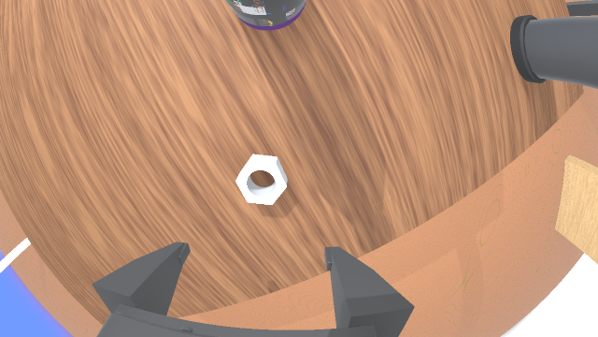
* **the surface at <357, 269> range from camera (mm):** 104
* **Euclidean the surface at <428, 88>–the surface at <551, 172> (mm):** 2003
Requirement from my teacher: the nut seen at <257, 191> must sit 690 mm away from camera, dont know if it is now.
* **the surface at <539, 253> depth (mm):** 1367
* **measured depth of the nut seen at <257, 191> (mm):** 209
